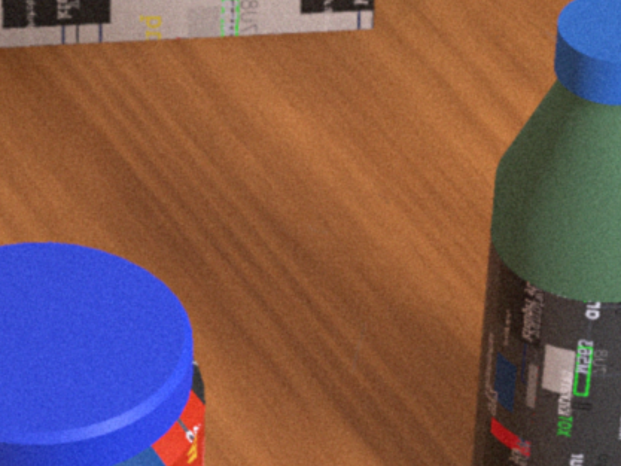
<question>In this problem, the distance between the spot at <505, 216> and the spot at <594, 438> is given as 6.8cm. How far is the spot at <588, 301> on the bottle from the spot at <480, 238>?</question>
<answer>around 17.5cm</answer>
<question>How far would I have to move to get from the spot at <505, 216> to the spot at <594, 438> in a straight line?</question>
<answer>6.8cm</answer>
